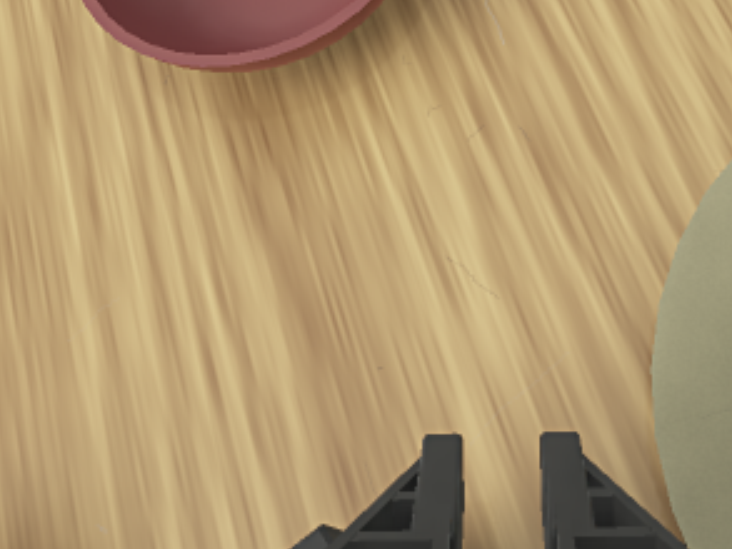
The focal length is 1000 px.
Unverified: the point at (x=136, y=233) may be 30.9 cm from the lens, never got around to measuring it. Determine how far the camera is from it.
25 cm.
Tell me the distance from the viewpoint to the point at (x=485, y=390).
21.5 cm.
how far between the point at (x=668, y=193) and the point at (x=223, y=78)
11.6 cm.
